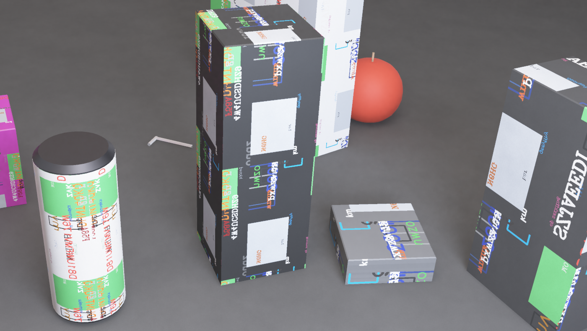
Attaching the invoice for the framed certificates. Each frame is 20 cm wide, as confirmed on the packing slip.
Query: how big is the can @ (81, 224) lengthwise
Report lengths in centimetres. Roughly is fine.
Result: 14
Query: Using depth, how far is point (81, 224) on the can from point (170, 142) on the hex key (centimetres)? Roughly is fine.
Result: 29
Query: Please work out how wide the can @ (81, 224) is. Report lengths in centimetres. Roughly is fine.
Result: 5
